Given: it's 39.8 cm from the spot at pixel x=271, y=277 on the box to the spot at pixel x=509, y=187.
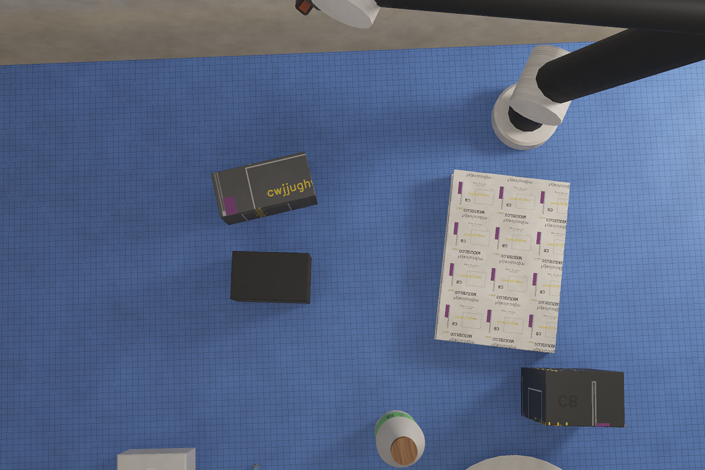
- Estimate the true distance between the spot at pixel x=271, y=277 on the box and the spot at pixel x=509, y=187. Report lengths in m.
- 0.398 m
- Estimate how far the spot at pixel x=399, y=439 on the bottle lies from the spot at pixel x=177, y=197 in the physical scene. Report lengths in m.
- roughly 0.56 m
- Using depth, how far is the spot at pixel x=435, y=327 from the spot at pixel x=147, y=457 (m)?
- roughly 0.481 m
